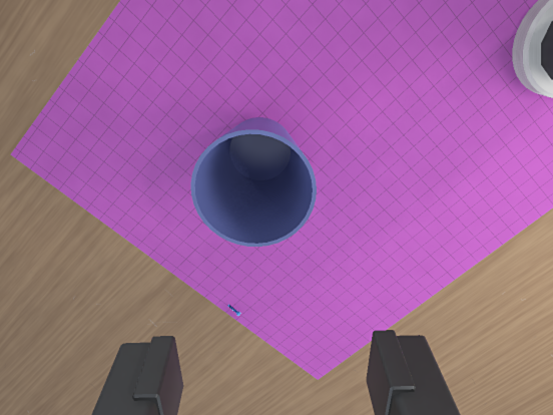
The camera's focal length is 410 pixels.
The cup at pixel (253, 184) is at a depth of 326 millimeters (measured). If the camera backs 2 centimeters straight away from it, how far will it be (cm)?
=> 34.6
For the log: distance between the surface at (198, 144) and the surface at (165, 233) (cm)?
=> 8.6
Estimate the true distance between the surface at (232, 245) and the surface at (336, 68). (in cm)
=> 16.9
